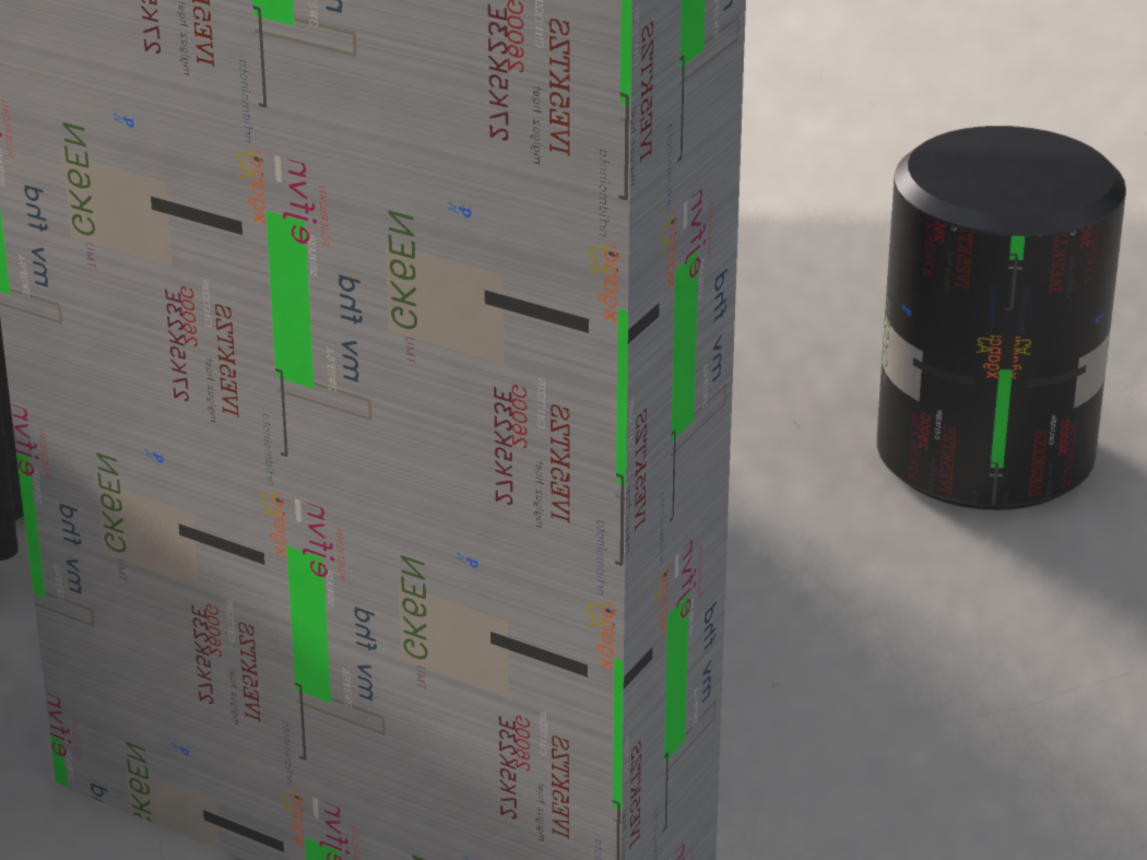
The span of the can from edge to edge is 73 mm.
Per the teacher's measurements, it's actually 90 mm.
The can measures 90 mm across.
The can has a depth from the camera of 1123 mm.
